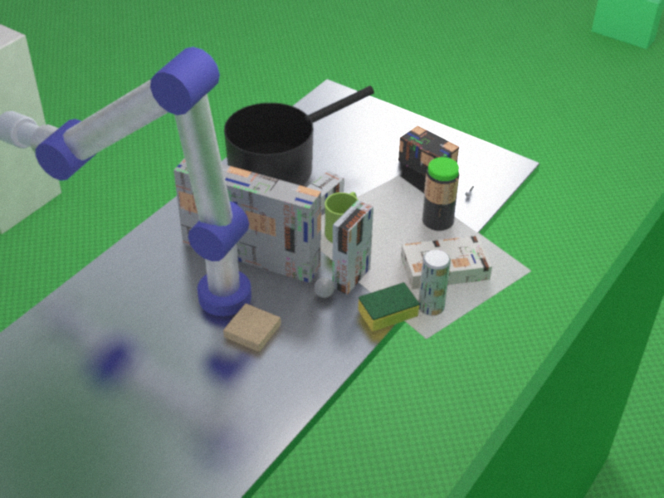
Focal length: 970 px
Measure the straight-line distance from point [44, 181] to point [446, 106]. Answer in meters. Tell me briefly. Somewhere around 1.62 metres.
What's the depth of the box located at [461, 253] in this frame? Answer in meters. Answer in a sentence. It's about 1.99 metres away.
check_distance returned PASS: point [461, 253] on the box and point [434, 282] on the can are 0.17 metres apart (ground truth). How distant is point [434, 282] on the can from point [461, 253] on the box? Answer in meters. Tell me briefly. 0.17 metres
